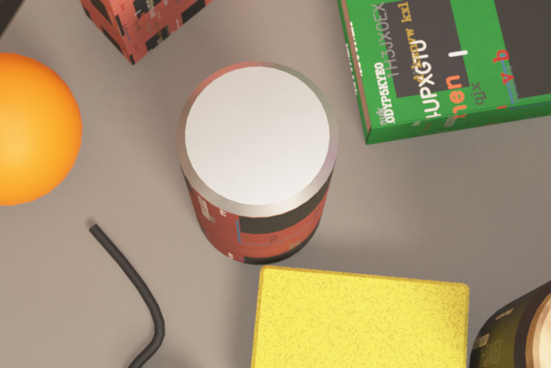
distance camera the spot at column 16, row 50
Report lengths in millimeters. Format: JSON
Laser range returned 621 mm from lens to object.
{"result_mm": 621}
